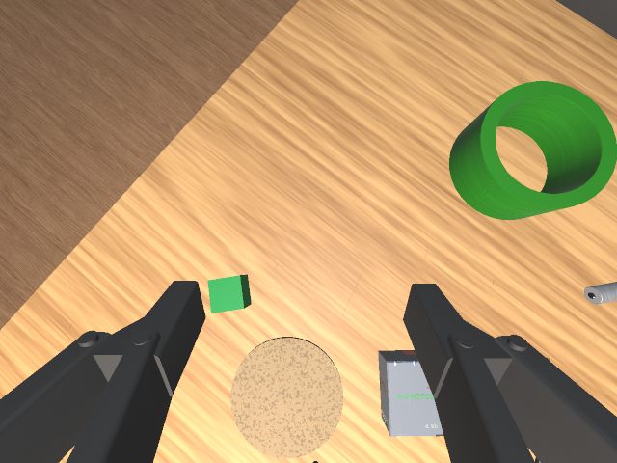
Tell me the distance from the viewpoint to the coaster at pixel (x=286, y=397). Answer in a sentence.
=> The z-distance from the camera to the coaster at pixel (x=286, y=397) is 22.6 centimetres.
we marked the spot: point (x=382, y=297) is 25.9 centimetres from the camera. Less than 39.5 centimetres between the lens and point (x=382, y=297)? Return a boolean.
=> true
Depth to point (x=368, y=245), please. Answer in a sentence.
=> The distance from the camera to point (x=368, y=245) is 26.5 centimetres.
